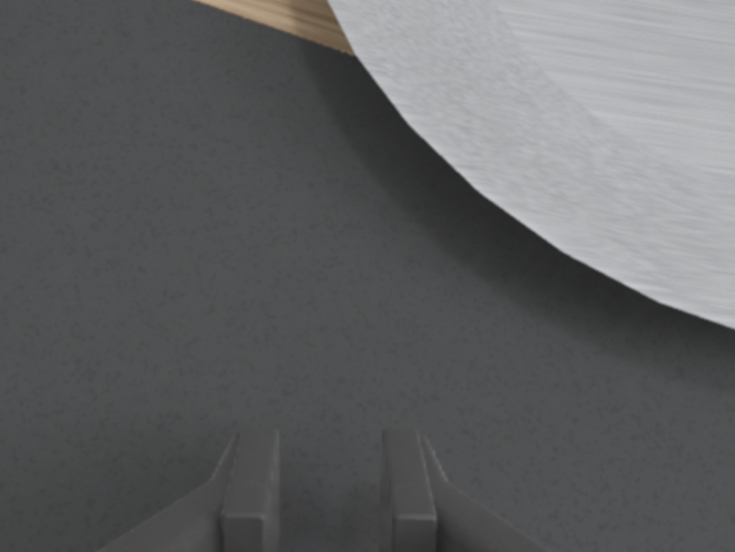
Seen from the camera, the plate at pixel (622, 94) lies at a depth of 21.8 cm.
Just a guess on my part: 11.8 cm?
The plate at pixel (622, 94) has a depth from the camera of 21.8 cm.
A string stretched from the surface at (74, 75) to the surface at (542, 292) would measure 12.3 cm.
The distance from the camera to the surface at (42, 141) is 18.4 cm.
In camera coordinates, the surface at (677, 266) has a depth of 18 cm.
